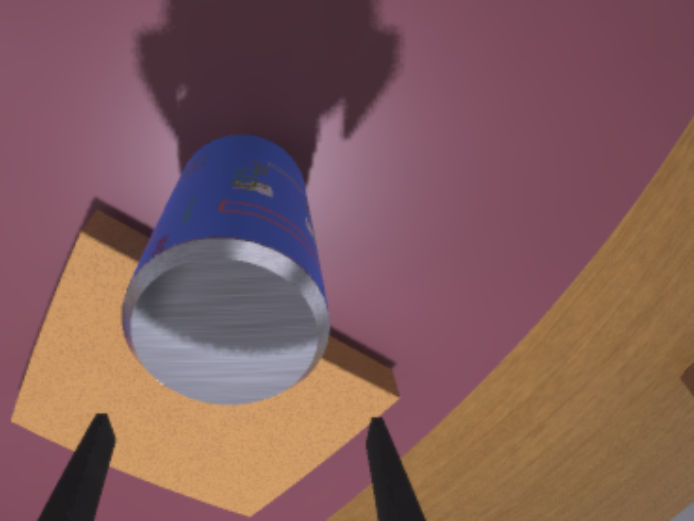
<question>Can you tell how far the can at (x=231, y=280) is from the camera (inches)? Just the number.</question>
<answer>4.9</answer>
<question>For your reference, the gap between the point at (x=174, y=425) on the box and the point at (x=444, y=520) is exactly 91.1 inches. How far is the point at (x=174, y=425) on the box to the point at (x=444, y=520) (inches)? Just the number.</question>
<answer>91.1</answer>
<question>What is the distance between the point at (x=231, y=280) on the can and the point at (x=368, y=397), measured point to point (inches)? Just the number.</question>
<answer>7.5</answer>
